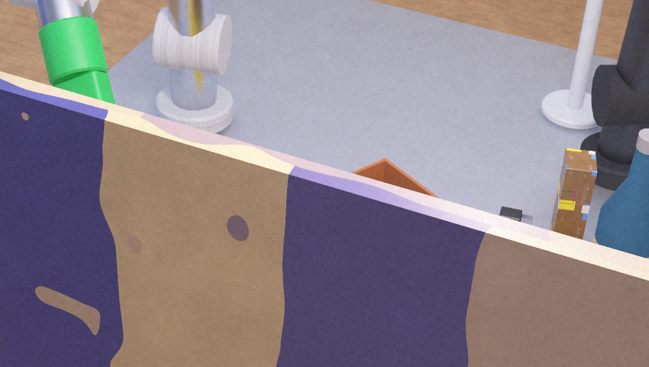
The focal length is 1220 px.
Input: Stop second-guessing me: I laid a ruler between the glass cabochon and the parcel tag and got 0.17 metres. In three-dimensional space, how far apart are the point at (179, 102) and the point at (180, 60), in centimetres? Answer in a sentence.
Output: I get 8.3 cm.
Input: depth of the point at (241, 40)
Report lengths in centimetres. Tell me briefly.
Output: Depth: 211.5 cm.
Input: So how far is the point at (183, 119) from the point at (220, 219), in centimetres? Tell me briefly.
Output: About 102.9 cm apart.
